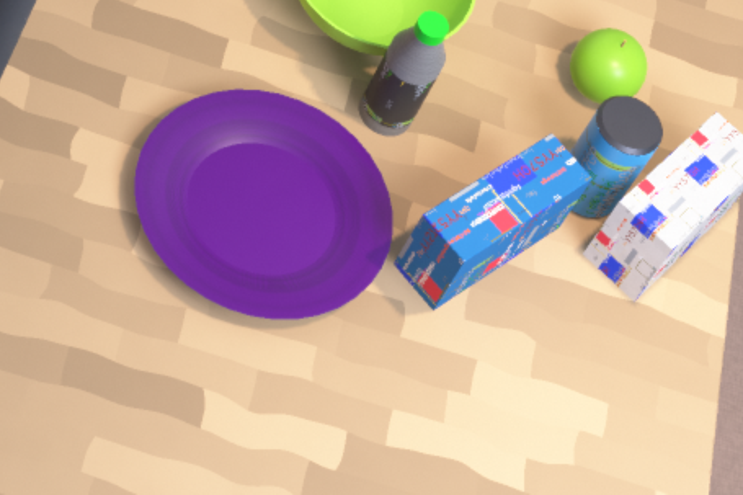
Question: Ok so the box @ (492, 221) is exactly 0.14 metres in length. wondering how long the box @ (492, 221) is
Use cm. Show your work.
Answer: Real size = 14.0 cm (given)
So the length is 14.0 cm.
